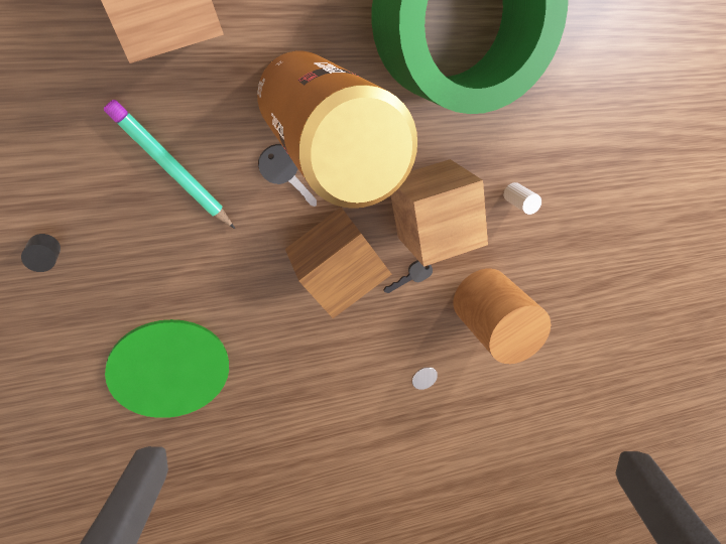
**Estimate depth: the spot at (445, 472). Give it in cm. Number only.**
55.8

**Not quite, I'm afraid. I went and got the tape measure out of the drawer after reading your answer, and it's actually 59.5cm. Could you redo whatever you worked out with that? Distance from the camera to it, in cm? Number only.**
59.5

